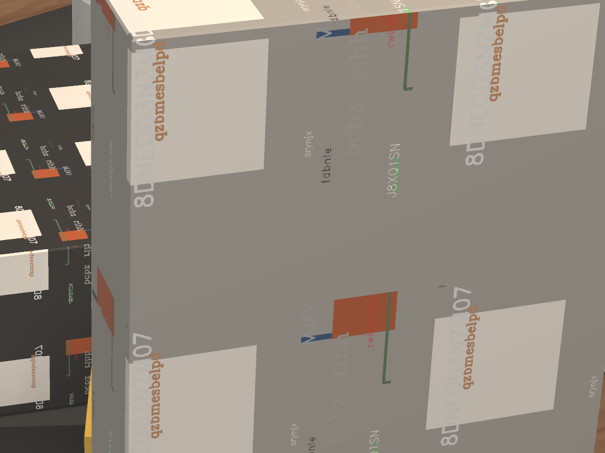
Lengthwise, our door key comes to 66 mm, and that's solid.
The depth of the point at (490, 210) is 865 mm.
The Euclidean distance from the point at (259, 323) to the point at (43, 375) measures 244 mm.
